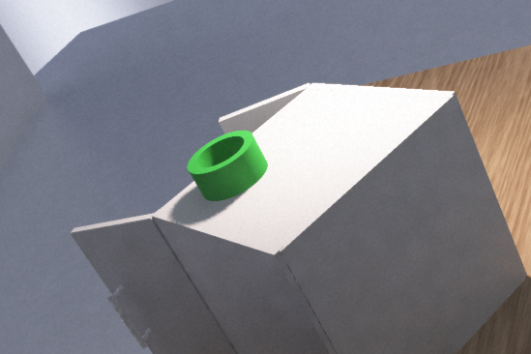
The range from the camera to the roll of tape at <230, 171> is 1.26 m.
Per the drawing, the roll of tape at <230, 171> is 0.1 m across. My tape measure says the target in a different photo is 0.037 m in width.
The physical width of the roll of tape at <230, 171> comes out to 0.1 m.
